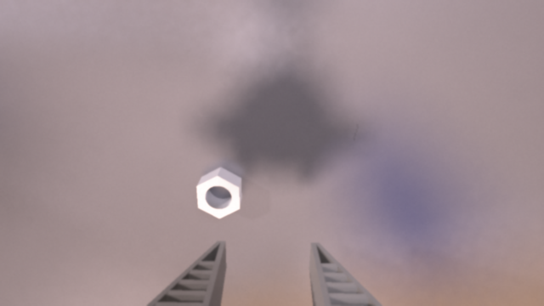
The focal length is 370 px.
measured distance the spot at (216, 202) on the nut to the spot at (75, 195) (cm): 6
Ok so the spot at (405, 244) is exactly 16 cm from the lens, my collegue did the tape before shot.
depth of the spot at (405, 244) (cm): 16
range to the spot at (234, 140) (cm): 14.4
